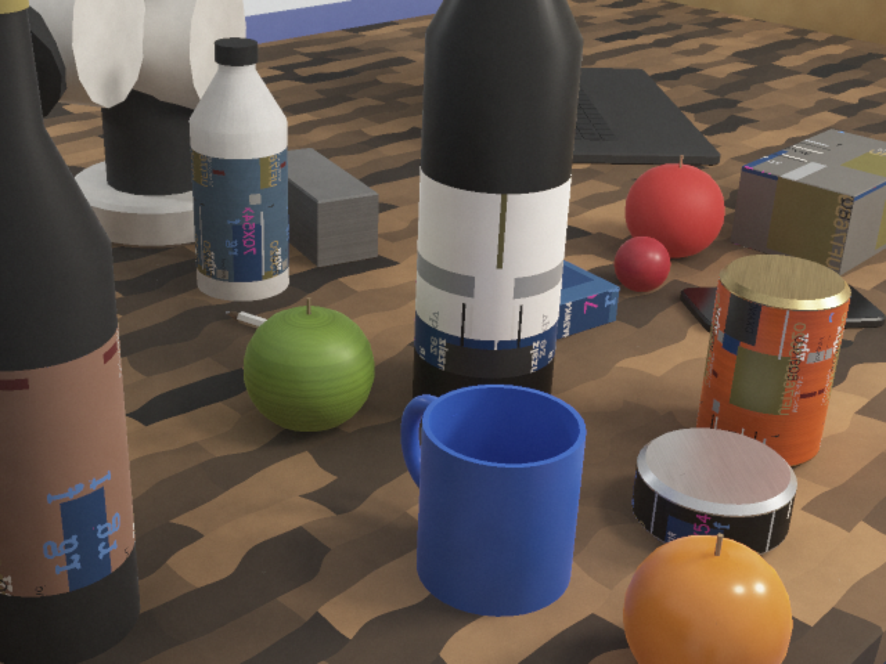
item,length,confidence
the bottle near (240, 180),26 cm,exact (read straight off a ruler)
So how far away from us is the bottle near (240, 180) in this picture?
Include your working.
True size = 26.0 cm (given)
Edges: (237, 37), (241, 300)
Apparent size = sqrt((241 - 237)^2 + (300 - 37)^2) = 263 px
Focal length ≈ 1240 px
Depth = focal length * true size / apparent size = 1240 * 26.0 / 263 = 122.6 cm
